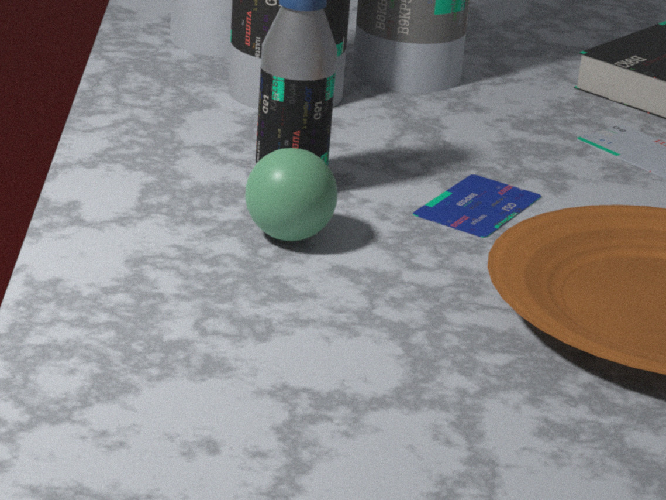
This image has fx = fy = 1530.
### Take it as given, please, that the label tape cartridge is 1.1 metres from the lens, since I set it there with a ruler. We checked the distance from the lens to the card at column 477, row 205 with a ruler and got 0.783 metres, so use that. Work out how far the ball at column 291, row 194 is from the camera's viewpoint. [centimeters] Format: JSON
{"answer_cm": 70.5}

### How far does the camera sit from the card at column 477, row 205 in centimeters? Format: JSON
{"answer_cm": 78.3}

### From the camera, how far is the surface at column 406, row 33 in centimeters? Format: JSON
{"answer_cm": 91.1}

